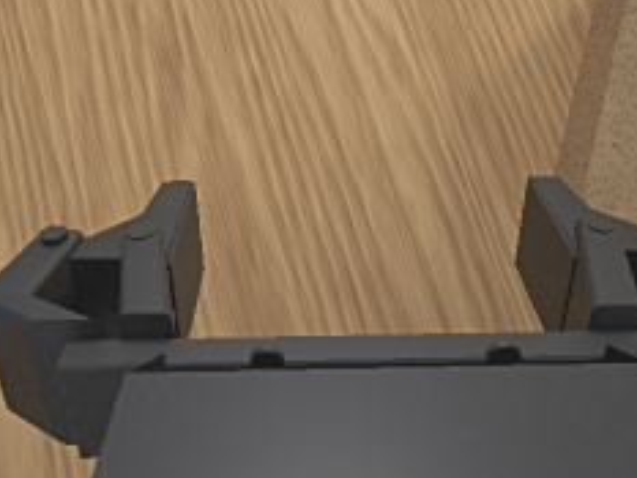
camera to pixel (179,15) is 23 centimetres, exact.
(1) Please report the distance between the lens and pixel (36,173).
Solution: 22.2 centimetres
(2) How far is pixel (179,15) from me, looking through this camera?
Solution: 23 centimetres
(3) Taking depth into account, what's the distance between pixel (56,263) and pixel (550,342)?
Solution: 9.4 centimetres
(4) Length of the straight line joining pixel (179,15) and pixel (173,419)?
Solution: 16.4 centimetres
